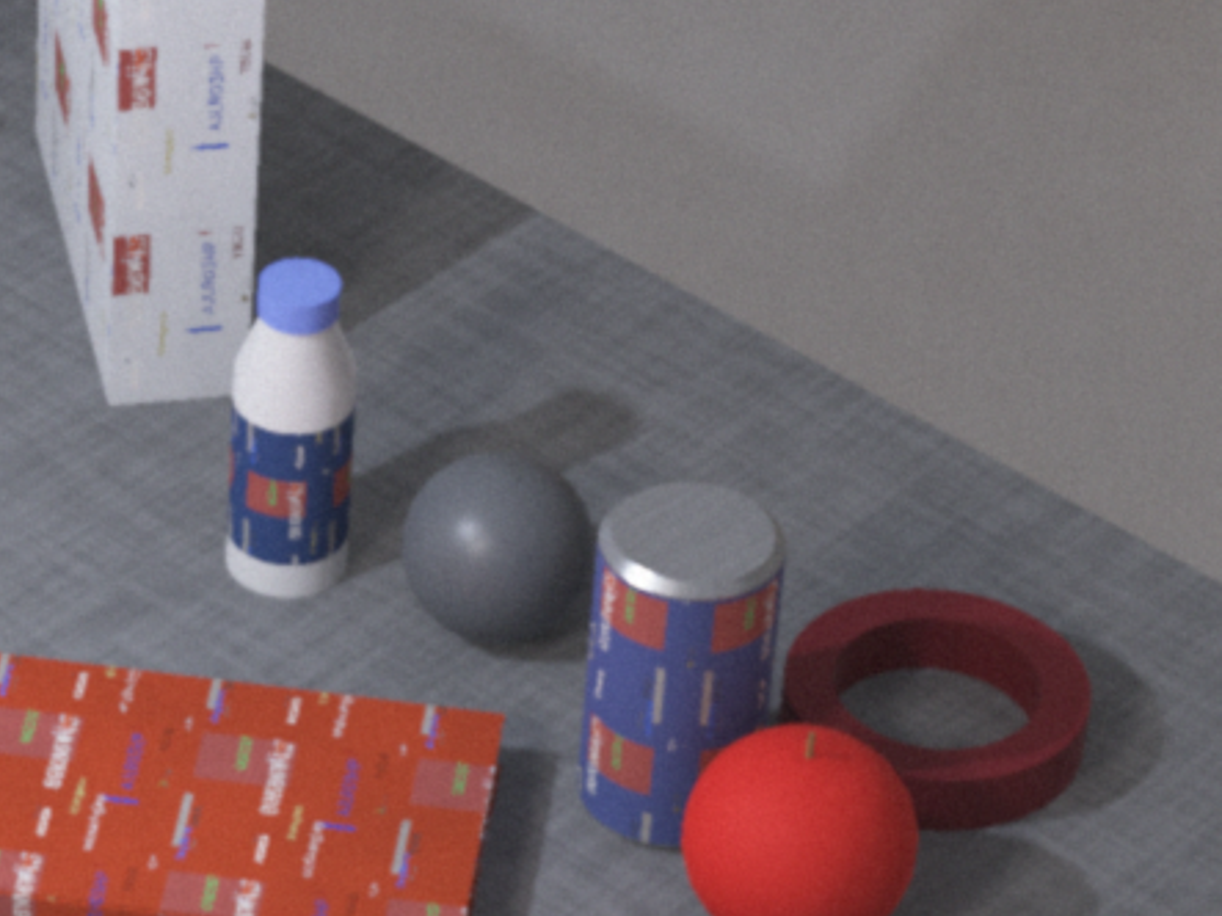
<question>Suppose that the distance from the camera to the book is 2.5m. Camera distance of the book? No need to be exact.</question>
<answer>2.5m</answer>
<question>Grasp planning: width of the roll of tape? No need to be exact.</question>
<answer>approx. 0.1m</answer>
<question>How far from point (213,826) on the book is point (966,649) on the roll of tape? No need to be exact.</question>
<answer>approx. 0.3m</answer>
